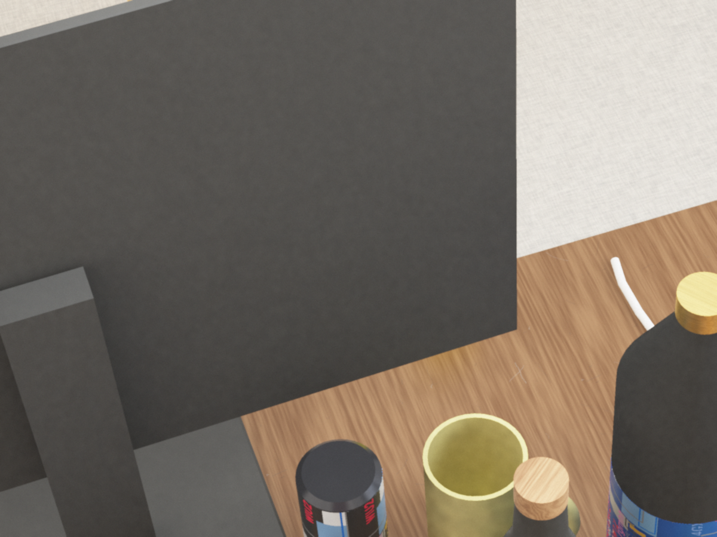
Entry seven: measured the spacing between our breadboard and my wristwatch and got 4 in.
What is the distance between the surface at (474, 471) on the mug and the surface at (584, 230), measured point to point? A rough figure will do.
The vector from the surface at (474, 471) on the mug to the surface at (584, 230) has a length of 55 in.
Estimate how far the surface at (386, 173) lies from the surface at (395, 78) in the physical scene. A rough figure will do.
The vector from the surface at (395, 78) to the surface at (386, 173) has a length of 3 in.
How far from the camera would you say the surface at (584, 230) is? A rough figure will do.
The depth of the surface at (584, 230) is 106 in.
